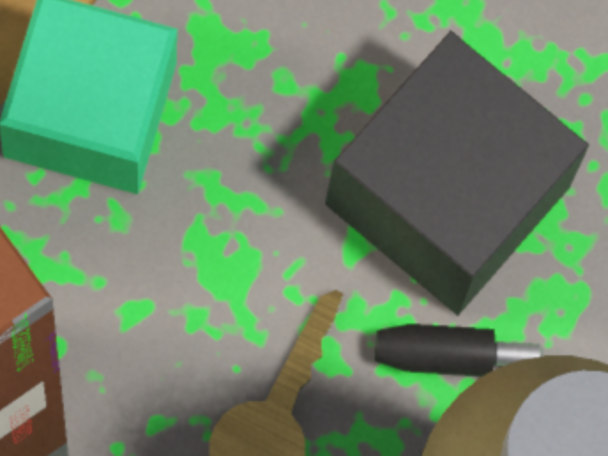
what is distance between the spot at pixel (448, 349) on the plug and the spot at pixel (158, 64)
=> 9 cm
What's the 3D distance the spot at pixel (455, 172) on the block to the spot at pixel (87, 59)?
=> 8.4 cm
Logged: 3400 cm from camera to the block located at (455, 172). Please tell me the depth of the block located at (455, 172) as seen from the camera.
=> I think there's been a mix-up: it looks like 79.9 cm, not 3400 cm.
